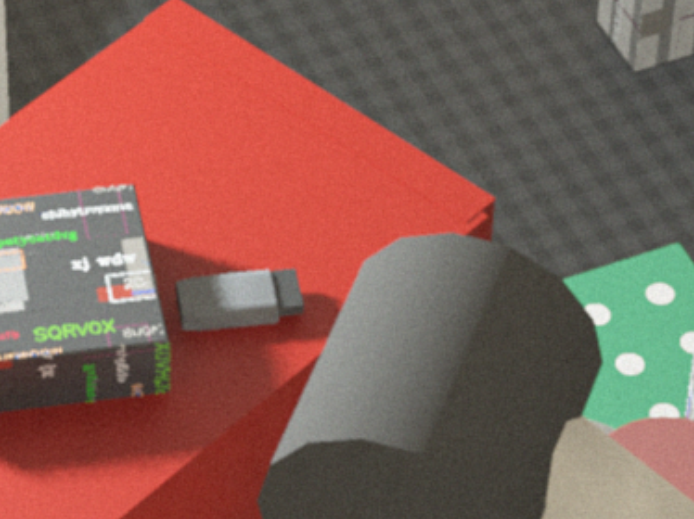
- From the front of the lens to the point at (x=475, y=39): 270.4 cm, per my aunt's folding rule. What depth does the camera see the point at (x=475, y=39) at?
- 270.4 cm.
